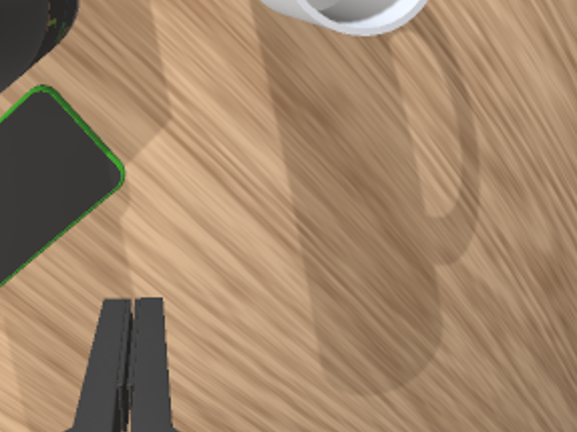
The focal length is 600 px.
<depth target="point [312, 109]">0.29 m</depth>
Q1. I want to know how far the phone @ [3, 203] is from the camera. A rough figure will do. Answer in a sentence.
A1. The distance between the lens and the phone @ [3, 203] is 0.26 m.

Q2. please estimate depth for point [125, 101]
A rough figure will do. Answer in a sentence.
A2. The depth of point [125, 101] is 0.27 m.

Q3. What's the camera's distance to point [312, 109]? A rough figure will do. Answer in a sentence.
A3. The camera is separated from point [312, 109] by 0.29 m.

